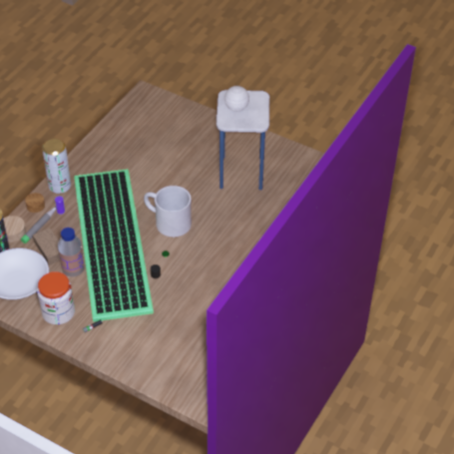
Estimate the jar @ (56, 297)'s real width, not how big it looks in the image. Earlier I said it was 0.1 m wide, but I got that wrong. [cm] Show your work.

Depth ~ 228.2 cm
Edges: (39, 300), (72, 295)
Size in pixels = sqrt((72 - 39)**2 + (300 - 295)**2) = 33 px
Focal length ~ 1100 px
True size = depth * size in pixels / focal length = 228.2 * 33 / 1100 = 6.8 cm
